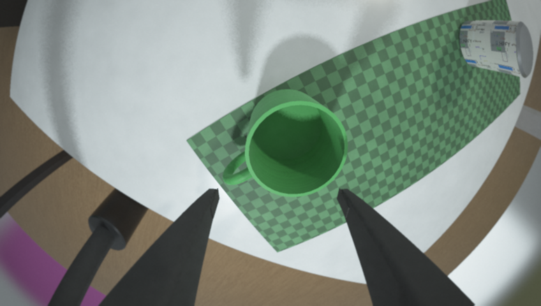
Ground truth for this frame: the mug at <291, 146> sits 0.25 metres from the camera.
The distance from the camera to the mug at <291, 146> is 0.25 metres.
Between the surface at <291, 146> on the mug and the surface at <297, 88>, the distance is 0.07 metres.
